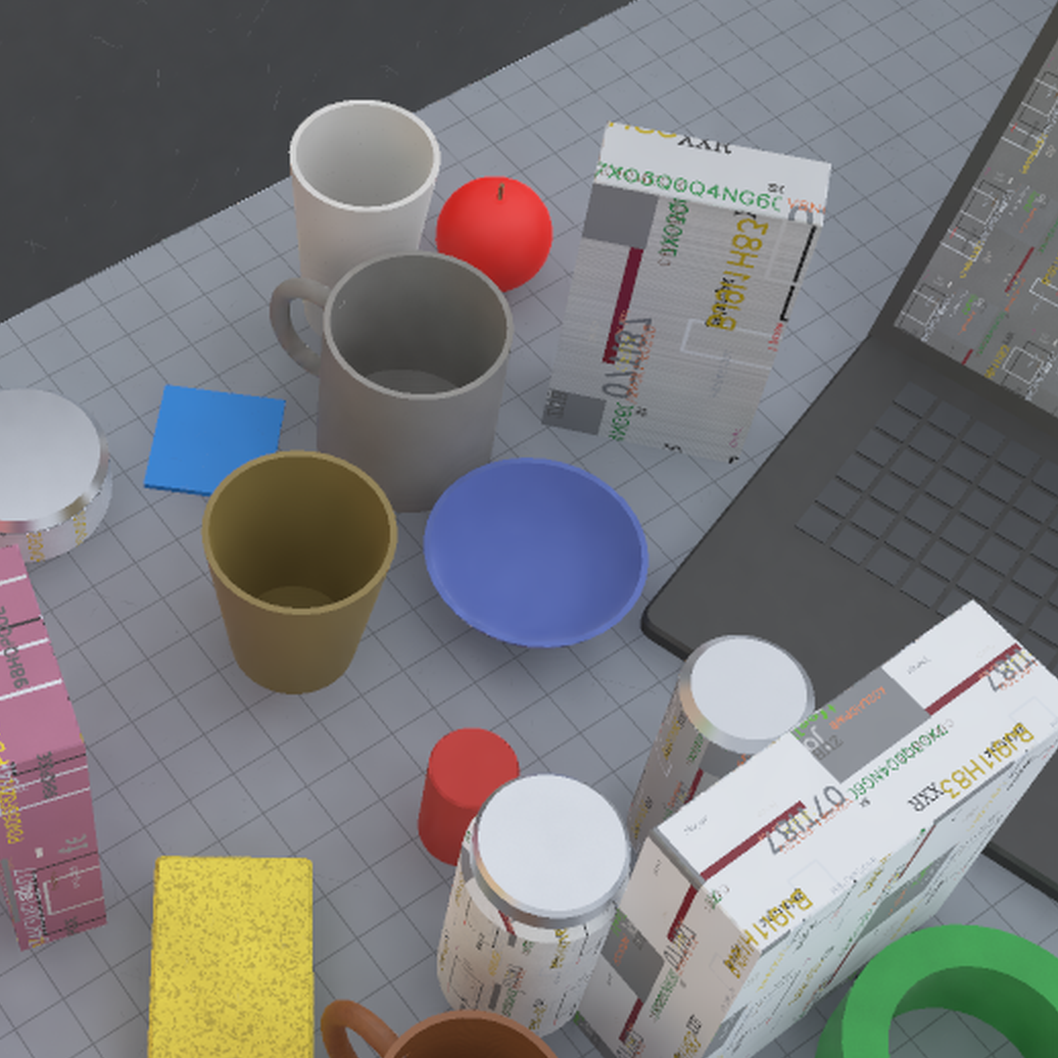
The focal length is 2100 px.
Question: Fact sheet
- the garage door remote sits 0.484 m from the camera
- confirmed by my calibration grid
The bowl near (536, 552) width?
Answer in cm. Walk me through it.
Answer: Distance from the camera ≈ 98.1 cm
Edge pixels: (425, 553), (646, 553)
Size in pixels = 646 - 425 = 221 px
Physical size = distance from the camera * size in pixels / focal length = 98.1 * 221 / 2100 = 10.3 cm
